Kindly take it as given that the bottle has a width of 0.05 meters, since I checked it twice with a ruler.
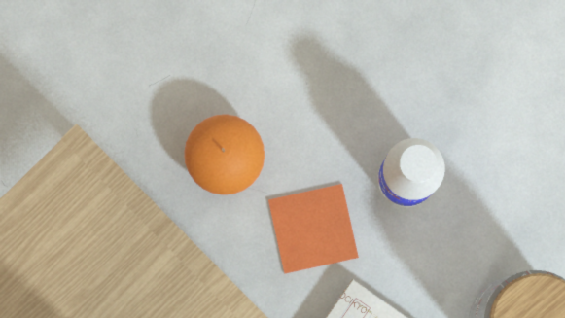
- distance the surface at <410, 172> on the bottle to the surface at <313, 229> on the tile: 0.16 meters
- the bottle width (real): 0.05 meters
